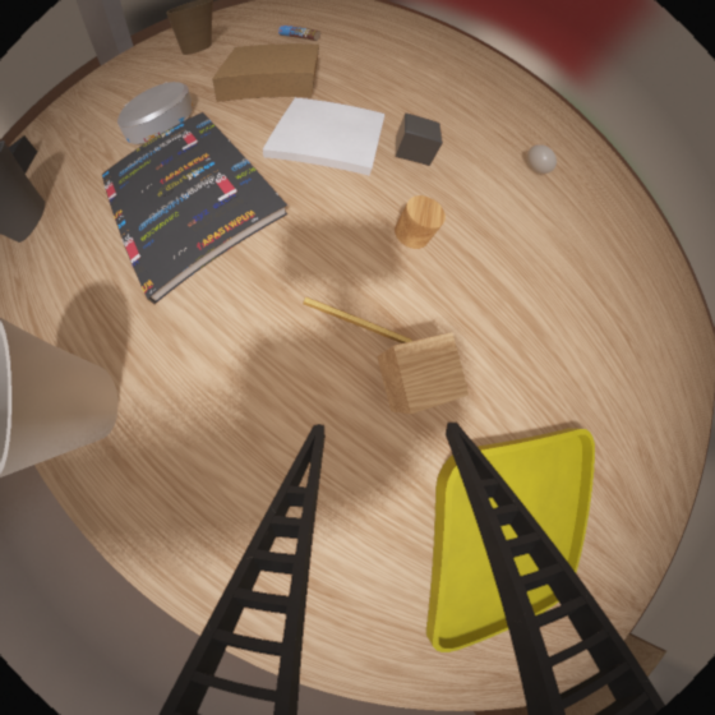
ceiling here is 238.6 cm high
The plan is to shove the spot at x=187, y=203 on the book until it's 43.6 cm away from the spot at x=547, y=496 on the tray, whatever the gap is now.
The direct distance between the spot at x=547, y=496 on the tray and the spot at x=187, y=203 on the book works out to 38.7 cm.
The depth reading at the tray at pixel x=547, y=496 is 19.9 cm.
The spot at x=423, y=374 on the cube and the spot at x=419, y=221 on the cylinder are 10.6 cm apart.
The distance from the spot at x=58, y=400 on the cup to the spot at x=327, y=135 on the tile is 28.1 cm.
